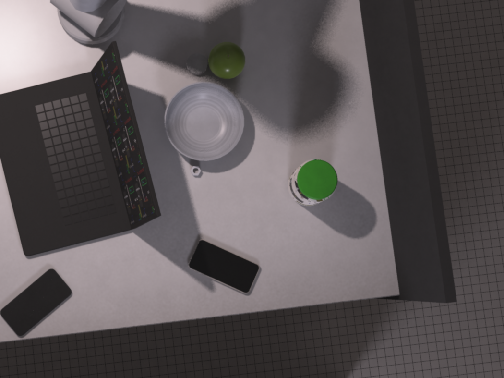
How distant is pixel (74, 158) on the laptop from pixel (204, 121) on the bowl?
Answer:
29 centimetres
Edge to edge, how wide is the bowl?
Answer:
17 centimetres
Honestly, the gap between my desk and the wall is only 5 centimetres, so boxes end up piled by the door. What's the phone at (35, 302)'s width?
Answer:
7 centimetres
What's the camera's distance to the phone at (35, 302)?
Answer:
208 centimetres
